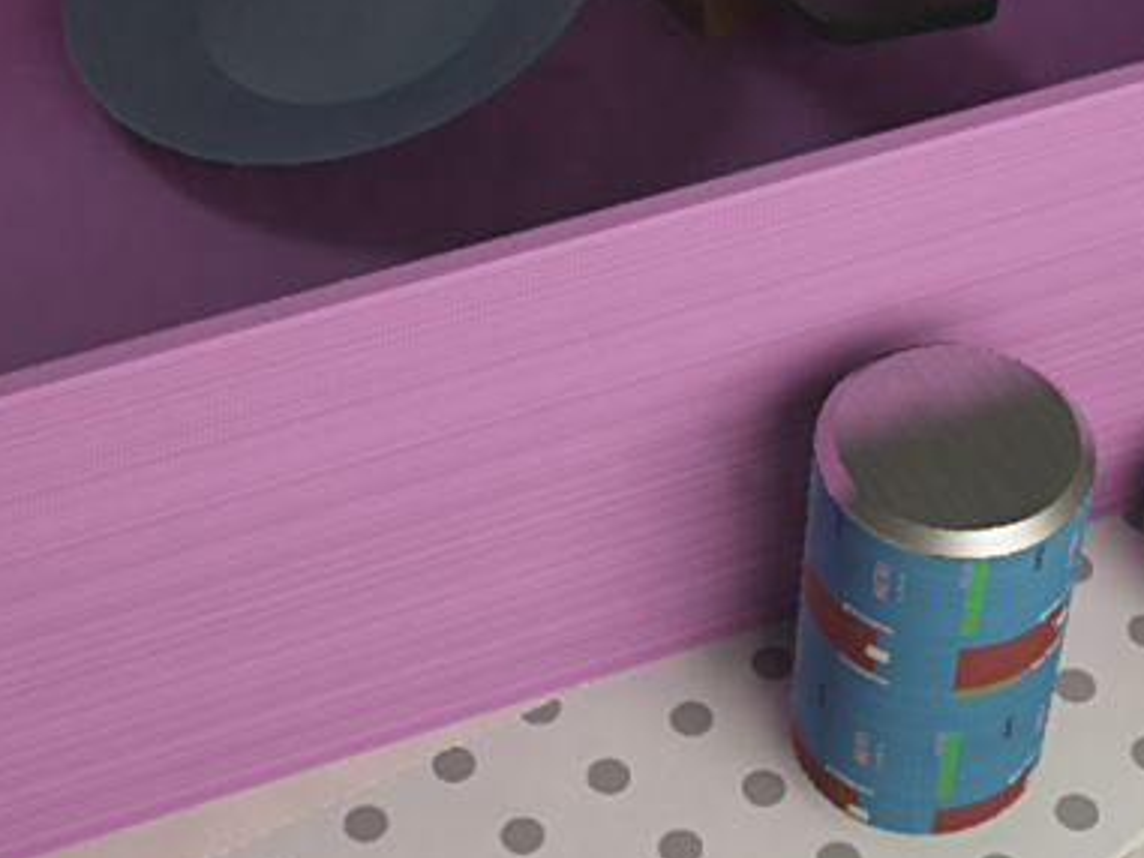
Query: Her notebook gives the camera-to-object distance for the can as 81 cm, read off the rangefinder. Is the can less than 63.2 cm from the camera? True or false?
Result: False
